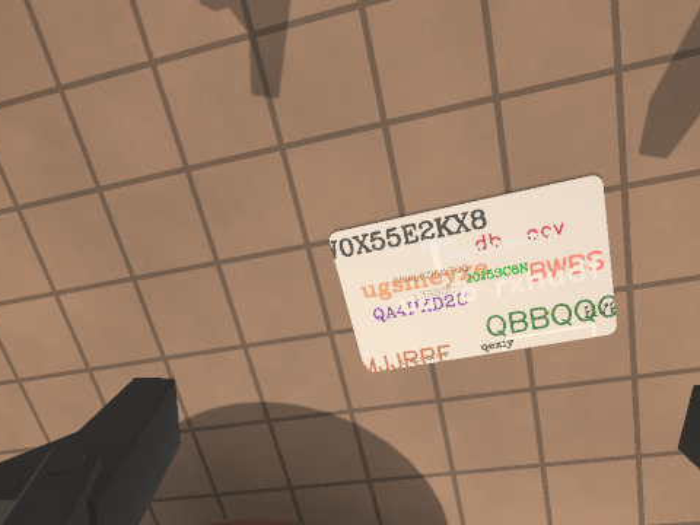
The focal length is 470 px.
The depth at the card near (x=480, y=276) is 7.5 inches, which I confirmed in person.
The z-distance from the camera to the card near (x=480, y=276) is 7.5 inches.
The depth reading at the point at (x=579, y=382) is 7.9 inches.
